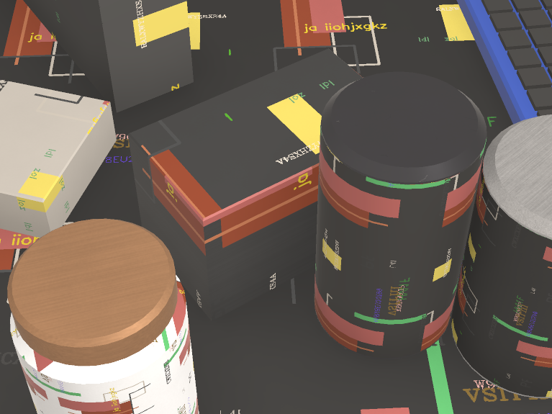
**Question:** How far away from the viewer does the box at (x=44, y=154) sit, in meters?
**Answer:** 0.505

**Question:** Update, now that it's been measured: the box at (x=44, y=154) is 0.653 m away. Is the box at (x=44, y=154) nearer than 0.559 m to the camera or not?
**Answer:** No.

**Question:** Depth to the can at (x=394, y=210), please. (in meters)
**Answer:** 0.485

